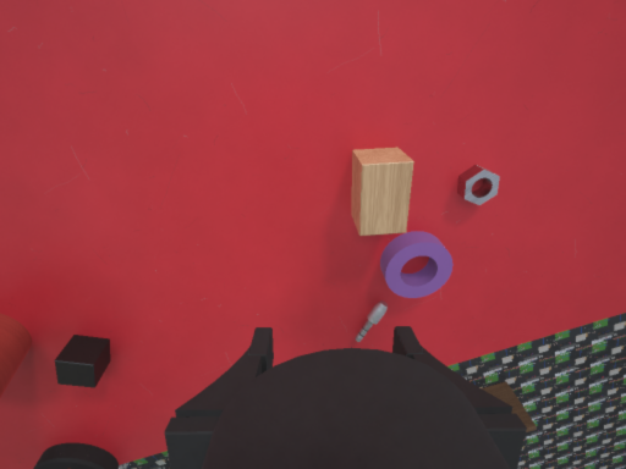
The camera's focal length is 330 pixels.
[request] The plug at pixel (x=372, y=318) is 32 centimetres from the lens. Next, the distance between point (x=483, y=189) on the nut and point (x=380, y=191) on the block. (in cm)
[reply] 9.9 centimetres
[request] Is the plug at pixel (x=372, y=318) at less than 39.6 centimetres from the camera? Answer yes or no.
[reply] Yes
